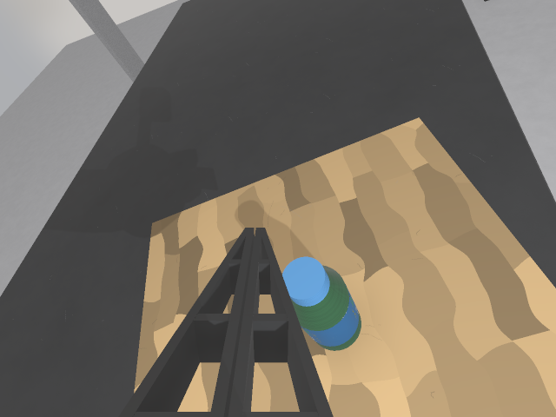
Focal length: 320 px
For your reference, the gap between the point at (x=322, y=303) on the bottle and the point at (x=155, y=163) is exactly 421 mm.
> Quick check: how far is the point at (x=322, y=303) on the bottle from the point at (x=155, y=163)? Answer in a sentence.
I'll go with the given 421 mm.
